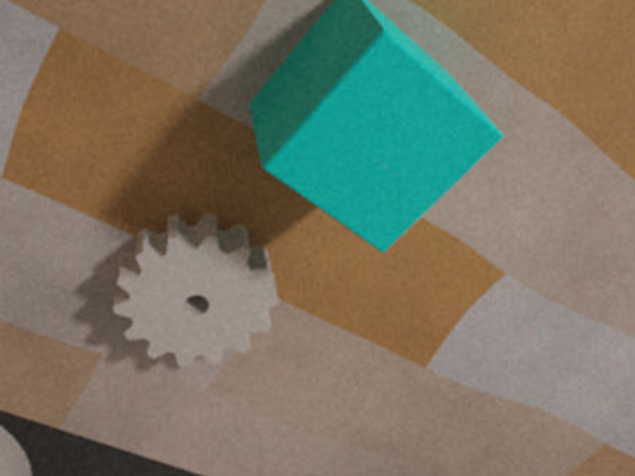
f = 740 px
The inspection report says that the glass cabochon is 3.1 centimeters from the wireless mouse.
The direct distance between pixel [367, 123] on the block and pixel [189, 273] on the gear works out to 6.5 centimeters.
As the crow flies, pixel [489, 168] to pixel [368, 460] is 11.1 centimeters.
